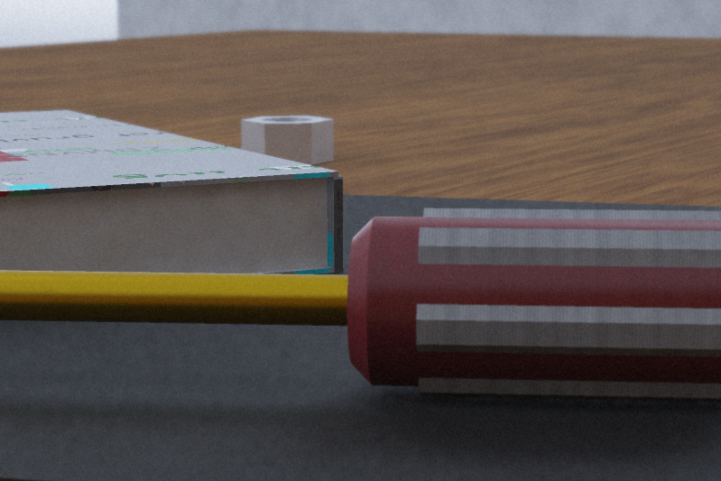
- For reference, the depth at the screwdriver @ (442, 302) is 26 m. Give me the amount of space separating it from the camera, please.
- Roughly 26cm. The 26 m figure must have the wrong number or unit.
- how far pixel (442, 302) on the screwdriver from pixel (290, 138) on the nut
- 33.8cm
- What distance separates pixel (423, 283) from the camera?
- 26.1cm
